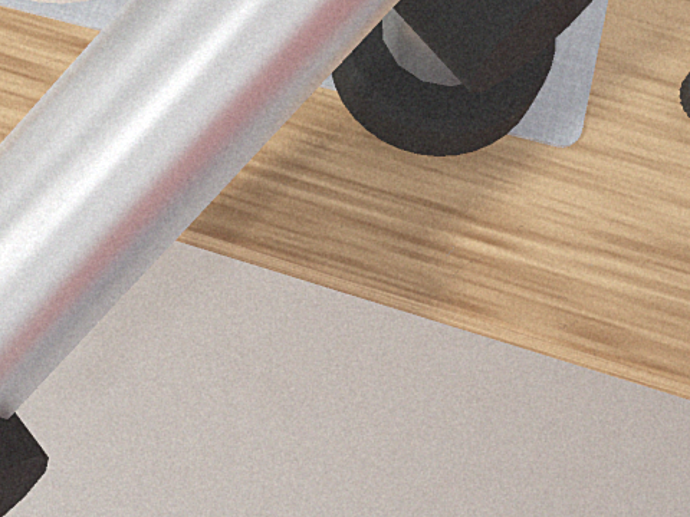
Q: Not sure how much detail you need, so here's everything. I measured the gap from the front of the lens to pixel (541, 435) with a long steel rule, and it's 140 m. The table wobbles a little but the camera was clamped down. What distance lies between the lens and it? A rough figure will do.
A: About 135 cm, going by the photo. Is 140 m a typo?
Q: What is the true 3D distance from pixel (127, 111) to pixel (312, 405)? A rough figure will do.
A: ~103 cm
